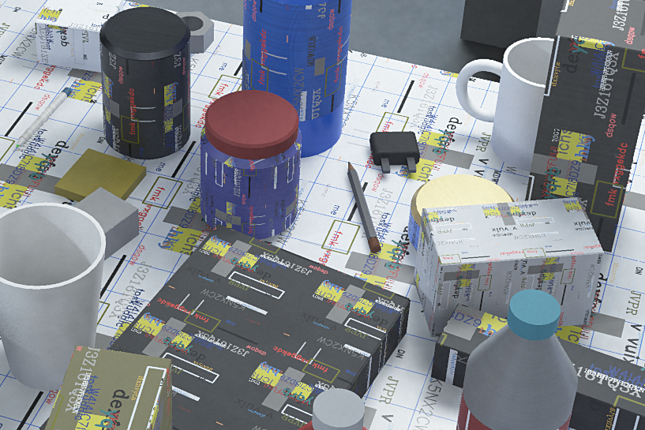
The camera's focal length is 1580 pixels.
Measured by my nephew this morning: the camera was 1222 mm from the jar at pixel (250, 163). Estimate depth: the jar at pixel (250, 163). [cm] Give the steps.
Distance: about 122.2 cm (given)
So the depth is 122.2 cm.
